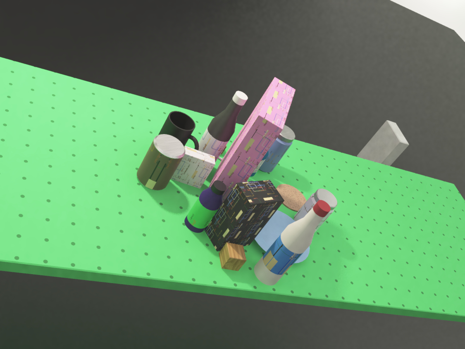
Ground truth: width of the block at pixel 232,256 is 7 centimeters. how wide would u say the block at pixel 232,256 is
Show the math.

True size = 7.0 cm, as given
There's nothing to calculate: the width is 7.0 cm.
